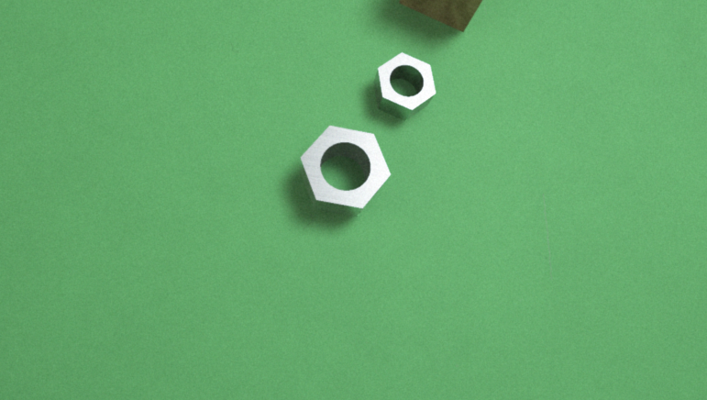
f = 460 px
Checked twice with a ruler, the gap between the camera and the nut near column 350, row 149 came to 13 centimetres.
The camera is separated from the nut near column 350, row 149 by 13 centimetres.
